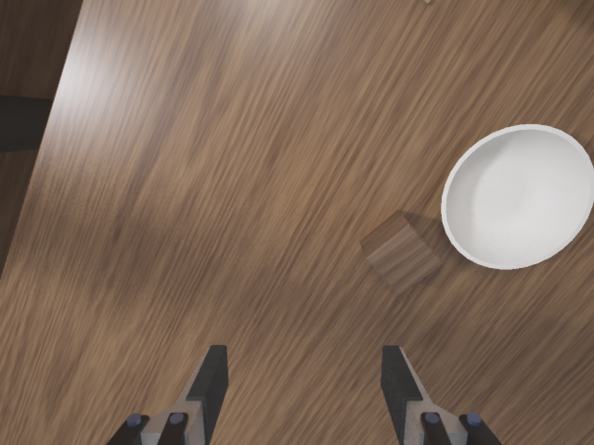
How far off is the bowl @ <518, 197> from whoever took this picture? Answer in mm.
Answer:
235
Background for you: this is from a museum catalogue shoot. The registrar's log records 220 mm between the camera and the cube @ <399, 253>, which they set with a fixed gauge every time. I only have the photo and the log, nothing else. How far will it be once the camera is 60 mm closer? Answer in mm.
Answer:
160
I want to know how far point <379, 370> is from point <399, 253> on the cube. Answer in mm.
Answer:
131
